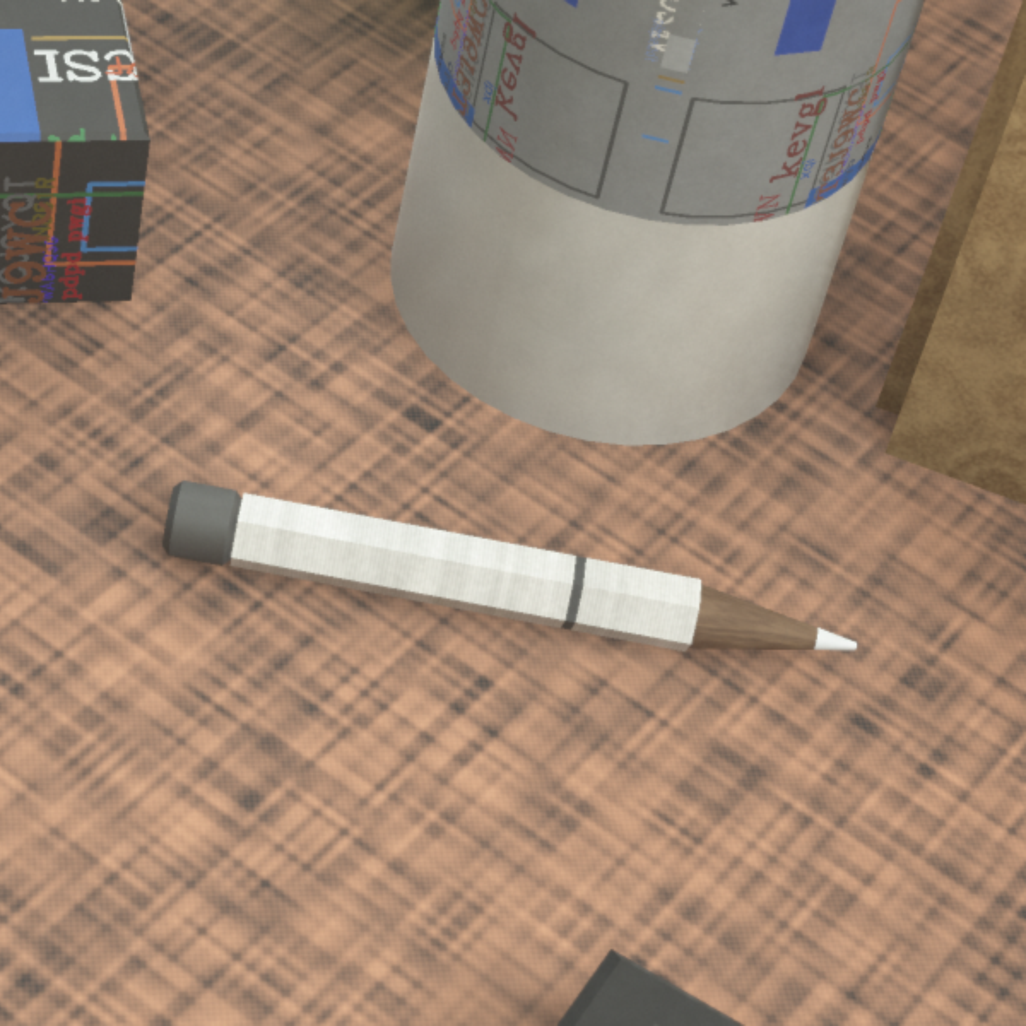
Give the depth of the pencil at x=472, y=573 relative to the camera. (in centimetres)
~40.1 centimetres
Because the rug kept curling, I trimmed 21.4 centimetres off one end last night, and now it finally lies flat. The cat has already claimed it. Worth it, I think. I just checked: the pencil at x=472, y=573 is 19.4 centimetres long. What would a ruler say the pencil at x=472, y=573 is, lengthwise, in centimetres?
19.4 centimetres
